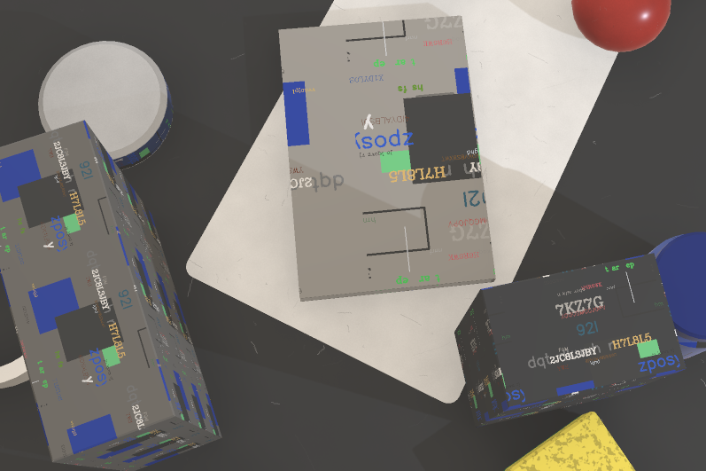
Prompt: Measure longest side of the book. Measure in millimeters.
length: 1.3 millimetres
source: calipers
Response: Roughly 192 millimetres. The 1.3 millimetres figure must have the wrong number or unit.

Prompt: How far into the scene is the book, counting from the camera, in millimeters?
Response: Around 791 millimetres

